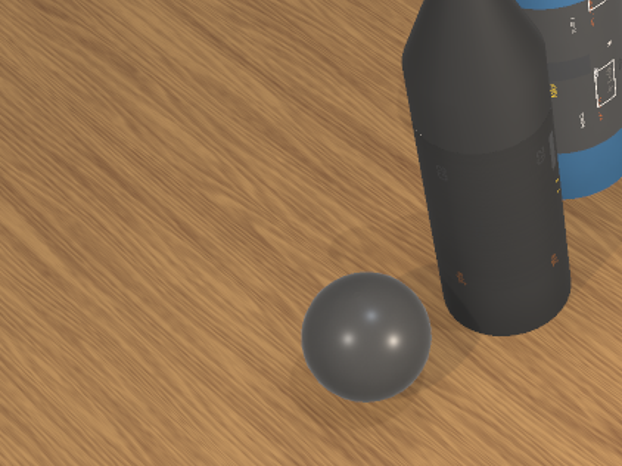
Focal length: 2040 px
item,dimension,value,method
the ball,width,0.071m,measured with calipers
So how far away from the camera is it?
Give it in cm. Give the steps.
Real size = 7.1 cm (given)
Edge pixels: (308, 366), (424, 308)
Size in pixels = sqrt((424 - 308)^2 + (366 - 308)^2) = 130 px
Depth = focal length * real size / size in pixels = 2040 * 7.1 / 130 = 111.4 cm
